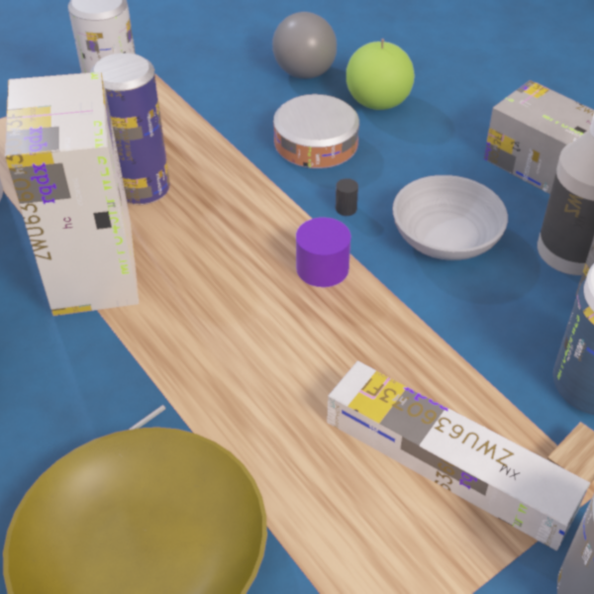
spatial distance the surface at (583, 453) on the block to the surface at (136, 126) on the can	459 mm
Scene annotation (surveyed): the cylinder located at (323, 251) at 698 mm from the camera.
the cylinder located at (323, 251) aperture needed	42 mm
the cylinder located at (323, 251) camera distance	698 mm
